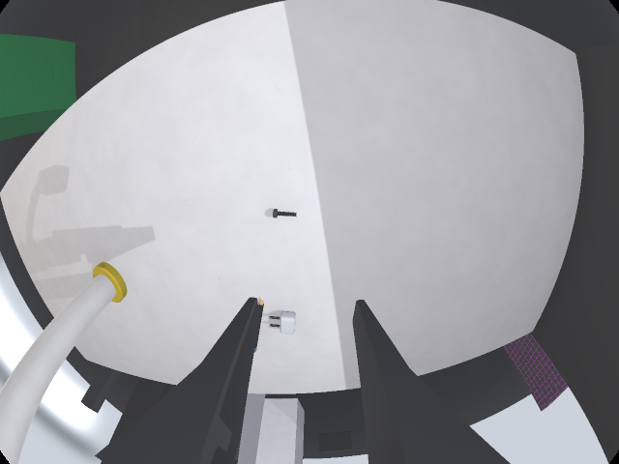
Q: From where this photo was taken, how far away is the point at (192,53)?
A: 8.5 in
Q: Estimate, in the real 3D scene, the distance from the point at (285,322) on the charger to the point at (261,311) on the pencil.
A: 1.7 in
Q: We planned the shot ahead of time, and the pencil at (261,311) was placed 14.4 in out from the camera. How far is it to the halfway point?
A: 7.2 in
